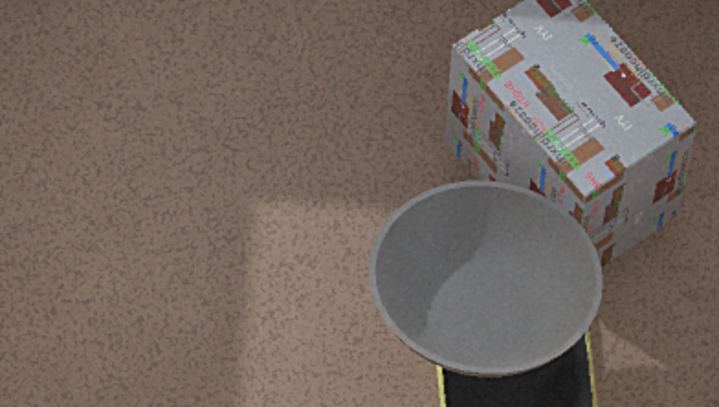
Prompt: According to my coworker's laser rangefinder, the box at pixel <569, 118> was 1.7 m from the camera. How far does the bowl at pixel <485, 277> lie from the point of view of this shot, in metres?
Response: 1.72 m

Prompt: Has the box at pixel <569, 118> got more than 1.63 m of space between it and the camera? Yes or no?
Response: yes

